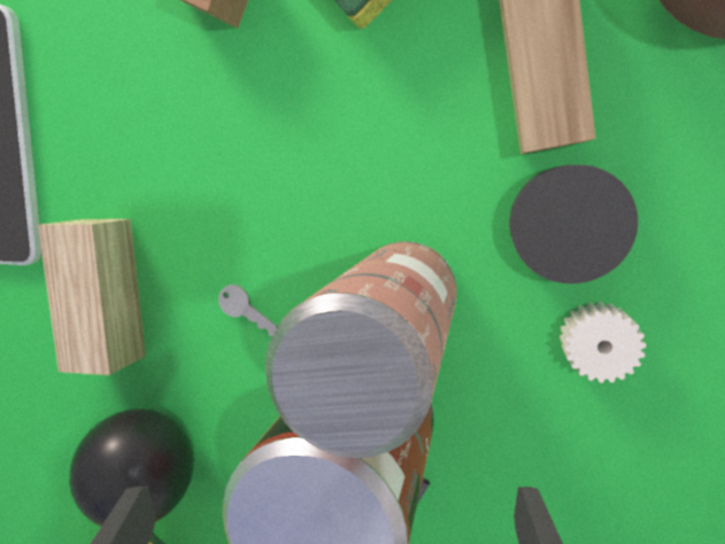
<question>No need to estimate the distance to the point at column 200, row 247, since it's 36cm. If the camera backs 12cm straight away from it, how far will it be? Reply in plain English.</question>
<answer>That would be 48cm.</answer>
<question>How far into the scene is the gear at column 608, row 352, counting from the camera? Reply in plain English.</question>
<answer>The distance between the lens and the gear at column 608, row 352 is 29.1cm.</answer>
